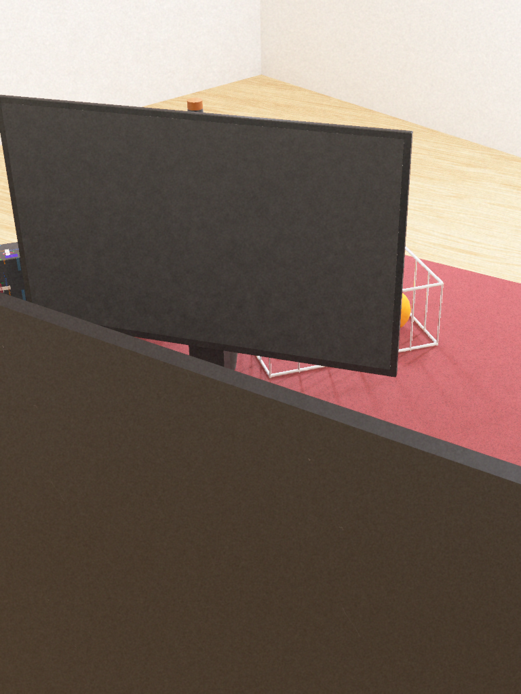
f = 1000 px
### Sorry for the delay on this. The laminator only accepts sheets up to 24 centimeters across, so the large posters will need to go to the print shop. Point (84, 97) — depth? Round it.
Depth: 481 centimeters.

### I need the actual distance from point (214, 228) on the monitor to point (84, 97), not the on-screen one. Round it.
Around 370 centimeters.

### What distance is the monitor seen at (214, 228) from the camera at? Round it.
I'd estimate 135 centimeters.

